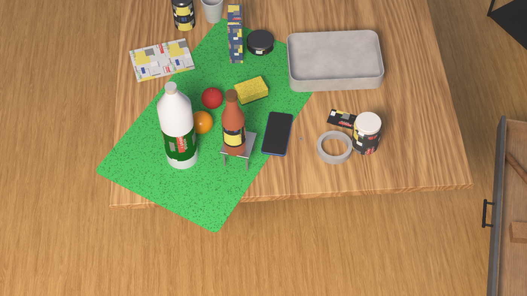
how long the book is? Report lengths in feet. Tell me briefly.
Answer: Estimated 0.6 ft.
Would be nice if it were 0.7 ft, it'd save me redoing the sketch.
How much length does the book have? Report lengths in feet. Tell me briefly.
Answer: About 0.6 ft.
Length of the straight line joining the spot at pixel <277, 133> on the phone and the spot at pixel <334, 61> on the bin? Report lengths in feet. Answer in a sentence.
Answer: They're about 1.1 ft apart.
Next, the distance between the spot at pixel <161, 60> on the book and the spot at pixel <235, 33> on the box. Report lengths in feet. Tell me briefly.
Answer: Roughly 0.9 ft in a straight line.
